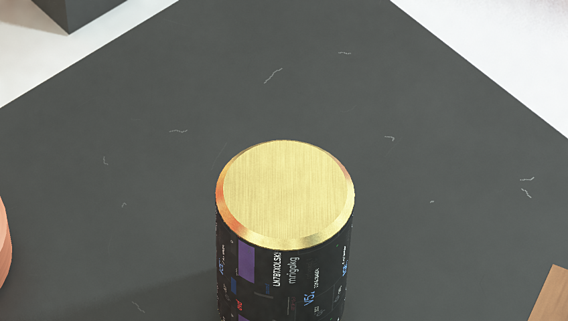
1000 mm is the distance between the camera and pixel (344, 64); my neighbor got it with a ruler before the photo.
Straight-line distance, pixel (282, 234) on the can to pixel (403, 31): 273 mm.
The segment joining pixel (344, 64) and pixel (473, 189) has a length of 123 mm.
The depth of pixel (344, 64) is 1000 mm.
